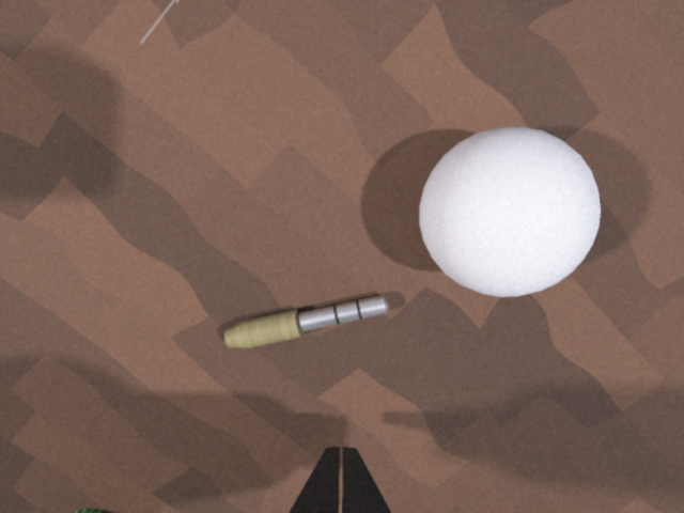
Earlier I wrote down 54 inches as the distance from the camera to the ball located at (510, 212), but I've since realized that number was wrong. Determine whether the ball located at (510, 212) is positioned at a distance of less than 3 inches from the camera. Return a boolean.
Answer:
false
